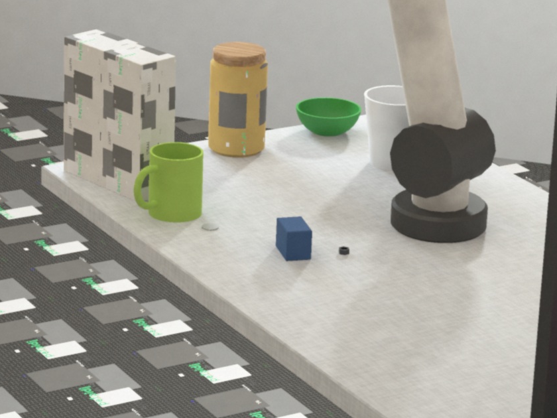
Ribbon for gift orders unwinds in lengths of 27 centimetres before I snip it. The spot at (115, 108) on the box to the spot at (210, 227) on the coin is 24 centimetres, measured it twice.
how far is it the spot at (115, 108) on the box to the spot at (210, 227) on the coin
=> 24 centimetres
